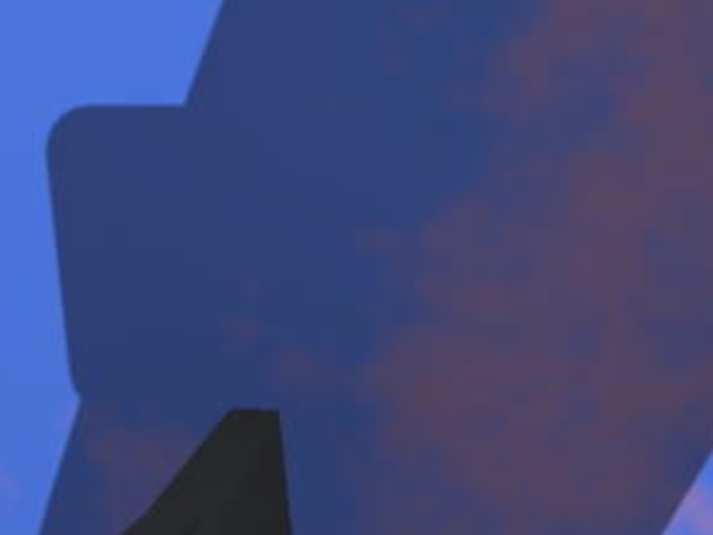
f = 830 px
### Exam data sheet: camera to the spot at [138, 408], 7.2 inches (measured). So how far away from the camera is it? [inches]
7.2 inches

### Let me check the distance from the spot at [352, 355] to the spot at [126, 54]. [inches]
about 2.8 inches

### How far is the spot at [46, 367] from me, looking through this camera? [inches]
about 7.2 inches

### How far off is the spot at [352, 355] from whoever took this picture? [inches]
about 6.7 inches

